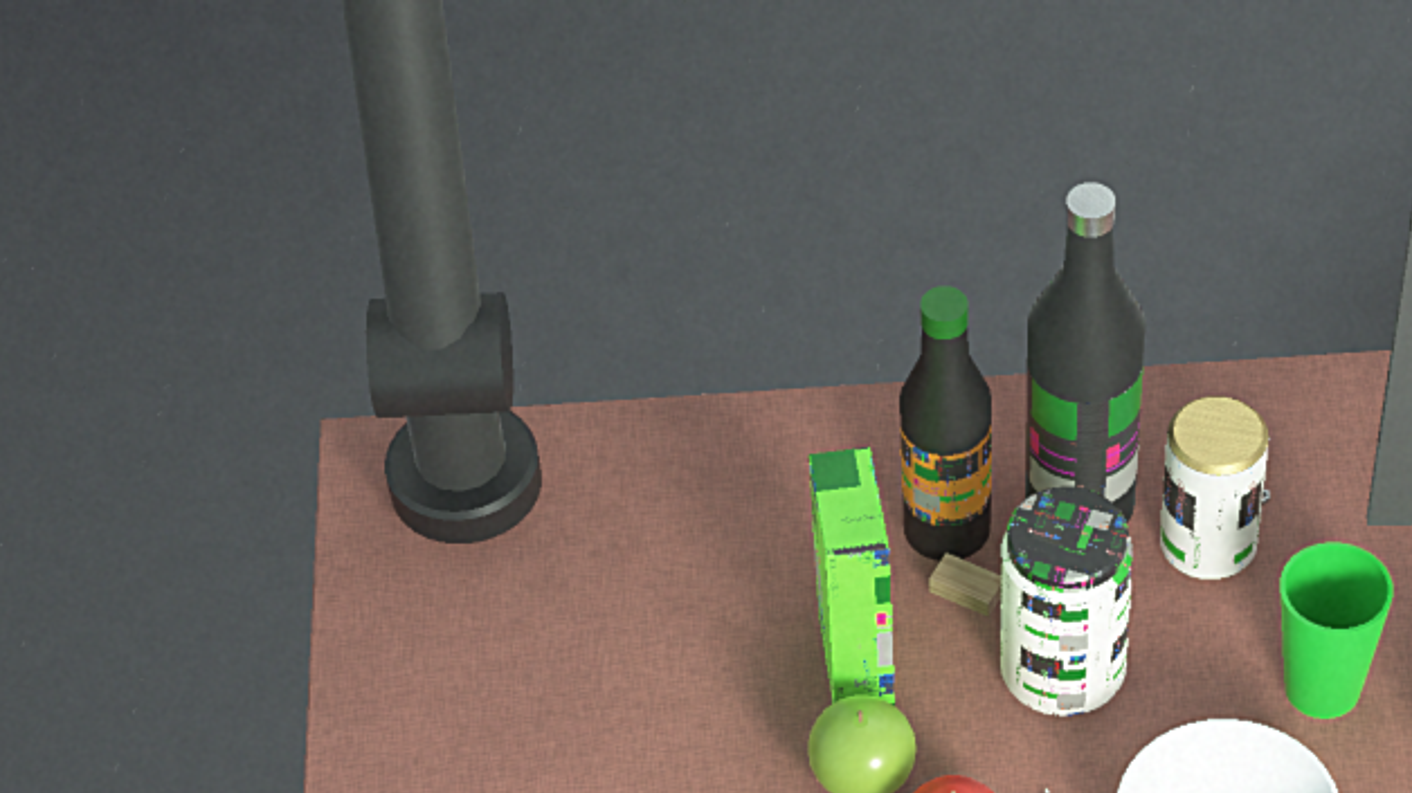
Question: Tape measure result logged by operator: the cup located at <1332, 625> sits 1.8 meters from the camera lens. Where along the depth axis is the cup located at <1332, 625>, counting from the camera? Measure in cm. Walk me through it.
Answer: Depth ≈ 180.0 cm (from the question)
So the depth is 180.0 cm.
